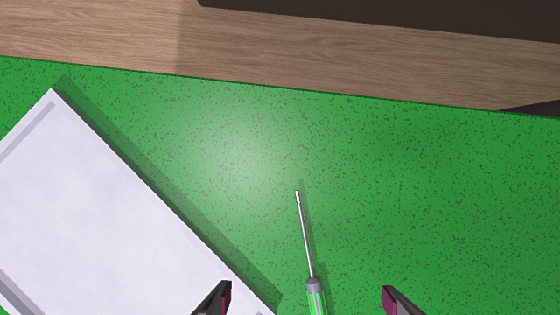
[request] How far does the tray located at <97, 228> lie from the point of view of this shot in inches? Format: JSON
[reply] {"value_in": 10.4}
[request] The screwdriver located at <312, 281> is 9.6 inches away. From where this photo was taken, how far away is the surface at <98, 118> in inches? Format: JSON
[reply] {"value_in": 10.1}
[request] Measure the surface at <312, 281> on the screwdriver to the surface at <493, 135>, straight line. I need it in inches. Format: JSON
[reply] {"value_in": 6.9}
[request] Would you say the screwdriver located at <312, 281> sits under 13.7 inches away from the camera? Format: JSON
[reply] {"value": true}
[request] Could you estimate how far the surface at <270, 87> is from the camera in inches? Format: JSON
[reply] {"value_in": 9.8}
